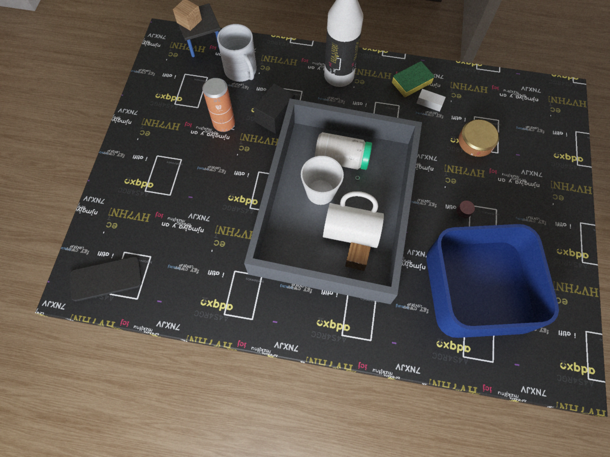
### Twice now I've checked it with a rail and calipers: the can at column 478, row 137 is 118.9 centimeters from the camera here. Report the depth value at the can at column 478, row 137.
118.9 centimeters

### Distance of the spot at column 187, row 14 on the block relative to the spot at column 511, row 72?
89.5 centimeters

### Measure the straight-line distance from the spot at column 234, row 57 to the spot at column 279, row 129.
21.4 centimeters

